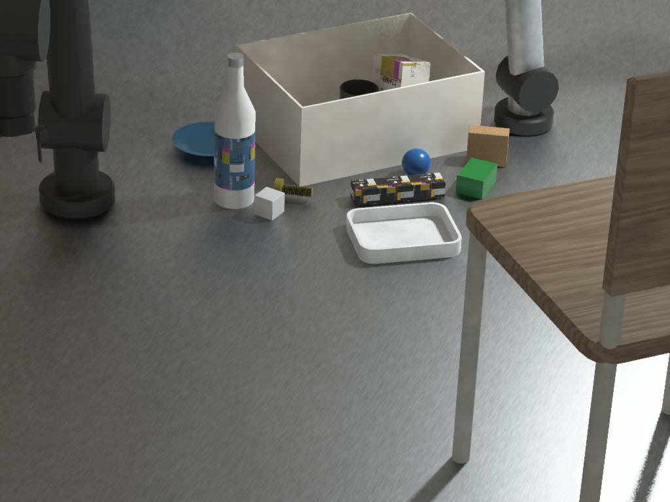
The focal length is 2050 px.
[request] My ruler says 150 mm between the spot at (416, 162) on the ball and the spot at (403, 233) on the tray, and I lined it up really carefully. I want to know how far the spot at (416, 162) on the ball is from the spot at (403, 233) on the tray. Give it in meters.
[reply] 0.15 metres.
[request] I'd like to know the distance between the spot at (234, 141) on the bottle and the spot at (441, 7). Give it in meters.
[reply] 0.76 metres.
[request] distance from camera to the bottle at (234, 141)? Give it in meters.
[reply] 2.74 metres.
